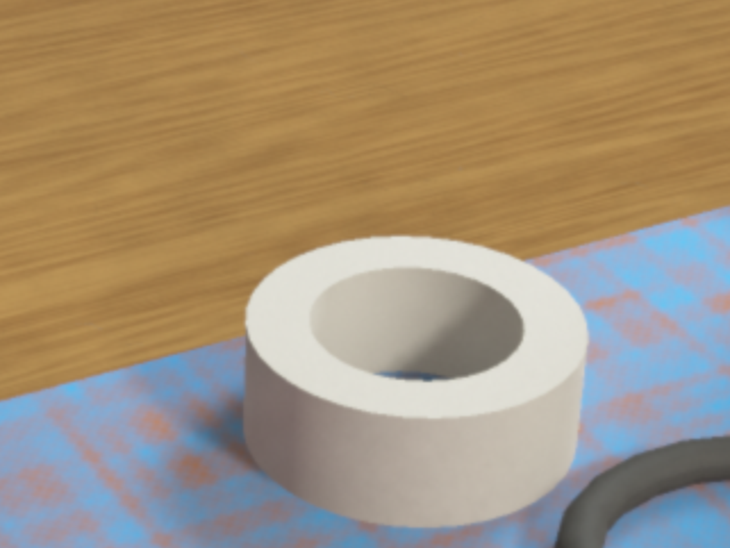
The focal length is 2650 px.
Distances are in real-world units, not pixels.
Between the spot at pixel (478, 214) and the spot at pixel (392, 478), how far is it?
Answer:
I'd say 133.8 cm.
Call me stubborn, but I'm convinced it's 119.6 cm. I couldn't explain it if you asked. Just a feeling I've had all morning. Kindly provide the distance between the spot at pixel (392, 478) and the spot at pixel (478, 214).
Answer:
Estimated: 133.8 cm.
